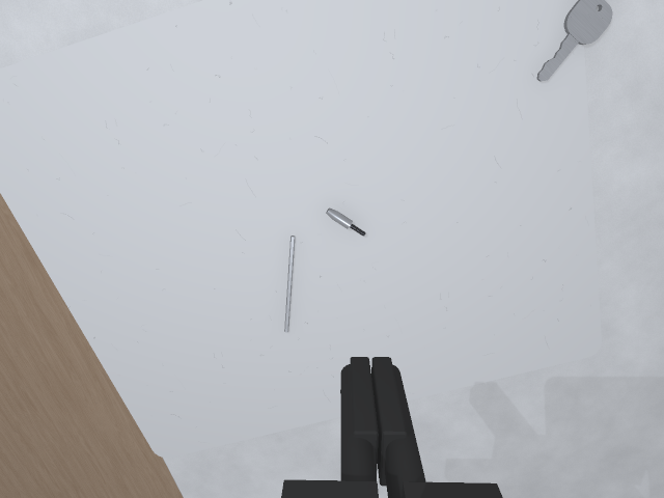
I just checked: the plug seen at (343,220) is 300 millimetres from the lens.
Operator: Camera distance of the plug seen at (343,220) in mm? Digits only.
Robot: 300
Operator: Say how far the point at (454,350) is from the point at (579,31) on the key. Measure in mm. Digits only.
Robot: 248
